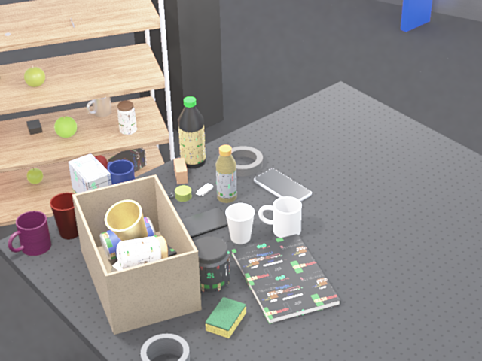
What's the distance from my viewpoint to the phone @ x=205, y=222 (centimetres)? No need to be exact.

about 225 cm

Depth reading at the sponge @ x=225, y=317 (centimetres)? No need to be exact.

about 195 cm

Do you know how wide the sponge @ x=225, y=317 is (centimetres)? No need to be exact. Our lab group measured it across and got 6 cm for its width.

6 cm

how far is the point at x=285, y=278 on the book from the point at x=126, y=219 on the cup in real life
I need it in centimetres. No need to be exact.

about 38 cm

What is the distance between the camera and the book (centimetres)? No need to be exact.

about 203 cm

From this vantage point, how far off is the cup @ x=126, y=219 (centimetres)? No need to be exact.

about 198 cm

